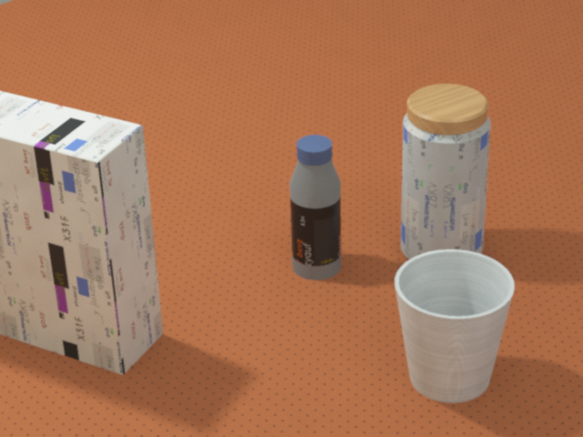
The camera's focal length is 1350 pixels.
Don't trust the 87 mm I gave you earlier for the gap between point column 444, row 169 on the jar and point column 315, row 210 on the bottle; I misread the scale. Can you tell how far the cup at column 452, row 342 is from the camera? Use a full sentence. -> The distance between the lens and the cup at column 452, row 342 is 999 mm.
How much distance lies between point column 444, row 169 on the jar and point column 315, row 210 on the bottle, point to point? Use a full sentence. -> Measured in 3D, the distance from point column 444, row 169 on the jar to point column 315, row 210 on the bottle is 115 mm.
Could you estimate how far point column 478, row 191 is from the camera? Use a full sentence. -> Point column 478, row 191 sits 1154 mm from the camera.
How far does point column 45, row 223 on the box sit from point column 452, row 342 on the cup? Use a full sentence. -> The distance from point column 452, row 342 on the cup to point column 45, row 223 on the box is 323 mm.
